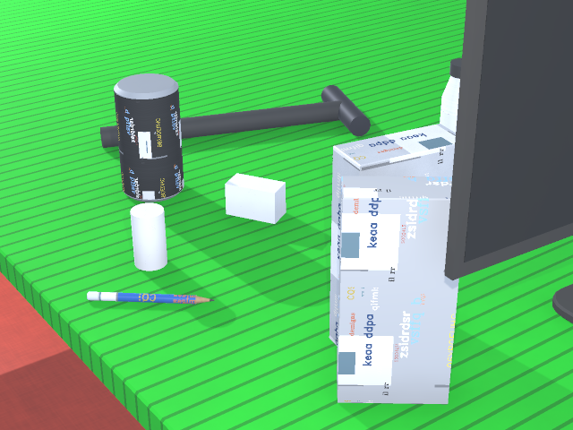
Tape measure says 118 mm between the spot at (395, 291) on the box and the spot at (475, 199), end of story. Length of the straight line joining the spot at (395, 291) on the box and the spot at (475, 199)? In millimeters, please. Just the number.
118
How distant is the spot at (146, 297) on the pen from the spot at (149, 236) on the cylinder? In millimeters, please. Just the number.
71
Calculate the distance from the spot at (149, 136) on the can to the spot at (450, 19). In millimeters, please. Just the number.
863
